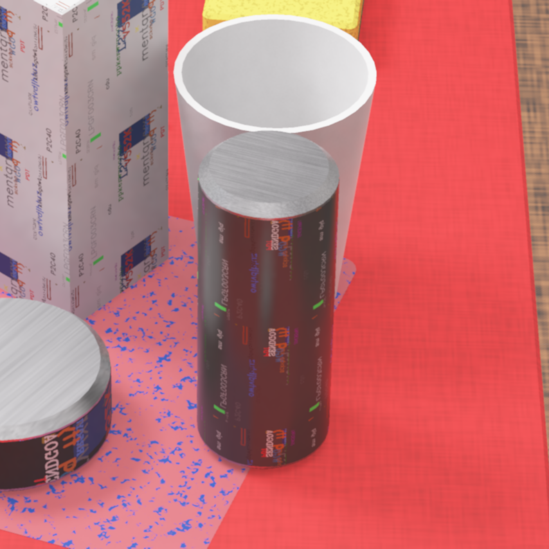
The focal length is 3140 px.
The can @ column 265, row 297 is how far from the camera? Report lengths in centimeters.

about 118.2 centimetres

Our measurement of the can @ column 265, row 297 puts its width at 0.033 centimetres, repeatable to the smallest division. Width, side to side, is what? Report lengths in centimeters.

I think there's been a mix-up: it looks like 5.2 centimetres, not 0.033 centimetres.

